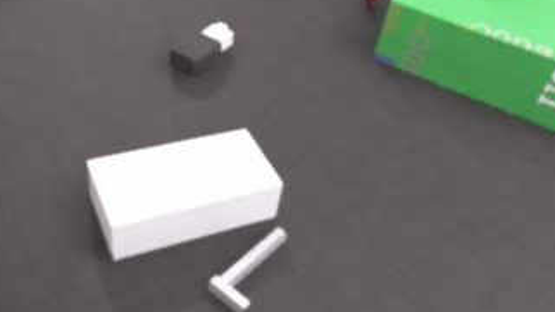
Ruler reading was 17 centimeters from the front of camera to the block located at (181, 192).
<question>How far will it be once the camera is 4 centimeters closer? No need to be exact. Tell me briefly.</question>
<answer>It works out to 13 centimeters.</answer>
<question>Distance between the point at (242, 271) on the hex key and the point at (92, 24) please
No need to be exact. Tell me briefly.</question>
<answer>Straight line: 15 centimeters.</answer>
